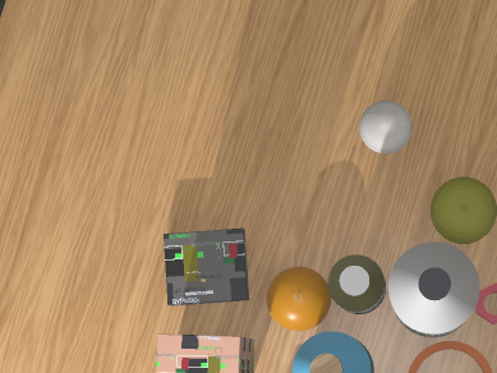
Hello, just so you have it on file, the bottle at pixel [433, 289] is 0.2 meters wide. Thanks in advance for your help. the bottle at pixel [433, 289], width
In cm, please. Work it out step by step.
Real size = 20.0 cm (your figure)
So the width is 20.0 cm.
